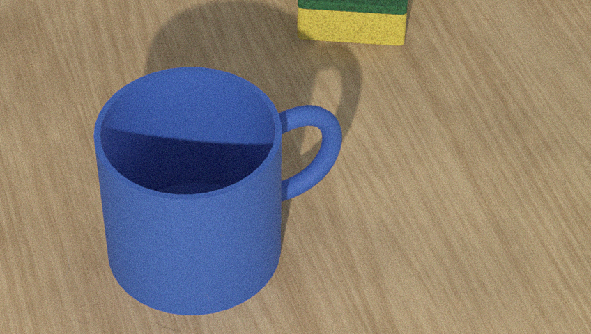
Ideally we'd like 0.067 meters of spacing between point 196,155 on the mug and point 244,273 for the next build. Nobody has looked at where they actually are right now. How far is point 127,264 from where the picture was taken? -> 0.727 meters.
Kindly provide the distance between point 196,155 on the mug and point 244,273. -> 0.079 meters.
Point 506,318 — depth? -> 0.736 meters.
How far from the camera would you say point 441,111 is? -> 0.834 meters.
